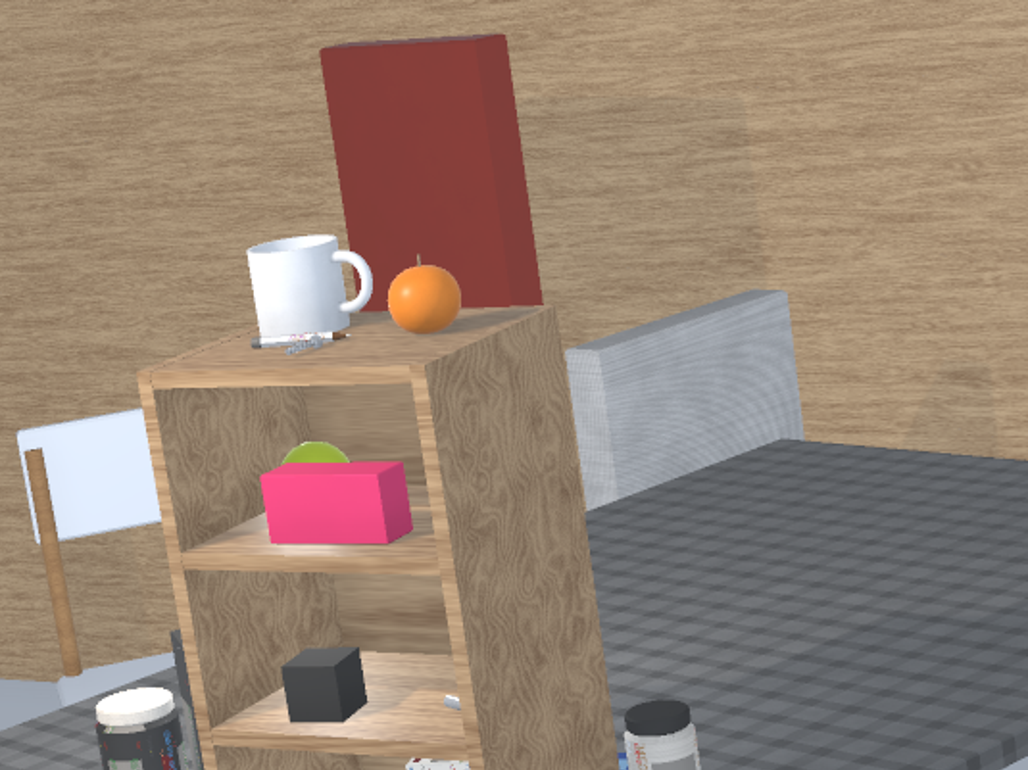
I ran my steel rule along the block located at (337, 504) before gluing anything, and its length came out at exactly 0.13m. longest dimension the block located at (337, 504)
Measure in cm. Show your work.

Actual size = 13.0 cm (your figure)
So the length is 13.0 cm.
